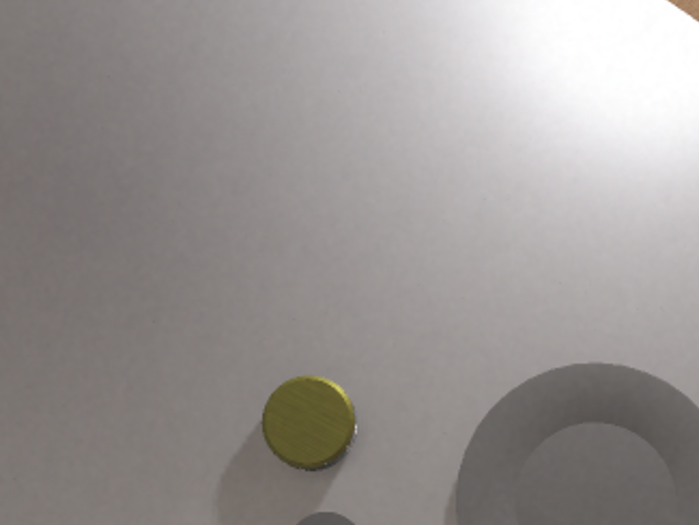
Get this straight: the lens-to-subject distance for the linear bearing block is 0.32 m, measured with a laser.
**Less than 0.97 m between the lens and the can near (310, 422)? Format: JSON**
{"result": false}

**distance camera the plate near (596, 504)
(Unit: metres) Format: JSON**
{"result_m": 1.42}

